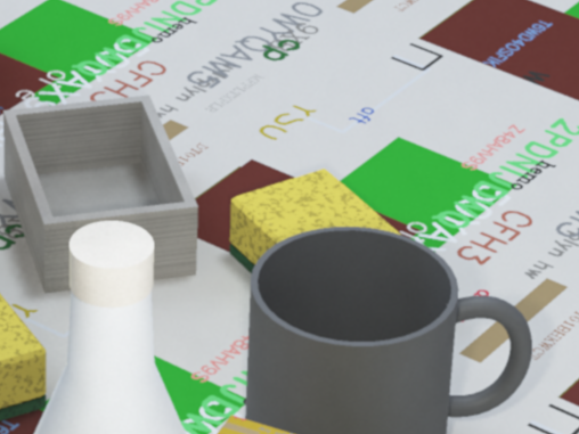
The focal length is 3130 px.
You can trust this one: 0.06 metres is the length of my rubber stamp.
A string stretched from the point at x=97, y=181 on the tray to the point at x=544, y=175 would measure 0.23 metres.
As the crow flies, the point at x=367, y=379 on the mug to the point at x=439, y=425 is 0.06 metres.
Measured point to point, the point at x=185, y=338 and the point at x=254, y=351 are 0.12 metres apart.
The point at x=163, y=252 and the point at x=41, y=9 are 0.26 metres apart.
